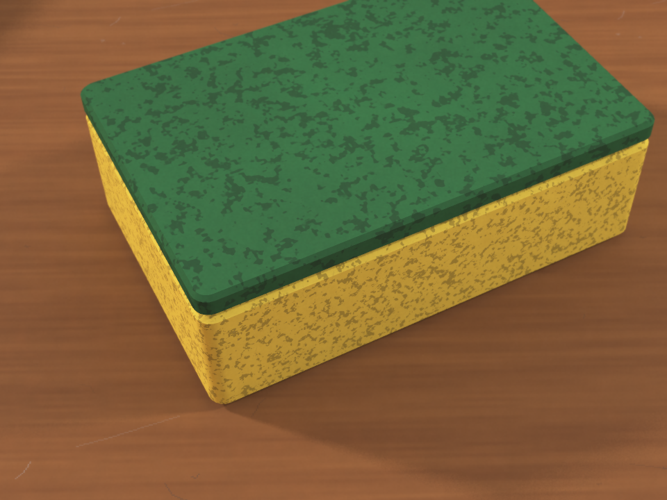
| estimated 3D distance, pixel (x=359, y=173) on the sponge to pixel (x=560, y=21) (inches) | 5 |
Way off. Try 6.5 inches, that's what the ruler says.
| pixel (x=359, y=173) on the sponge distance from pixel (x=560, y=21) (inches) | 6.5 |
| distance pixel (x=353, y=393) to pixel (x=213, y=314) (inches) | 2.2 |
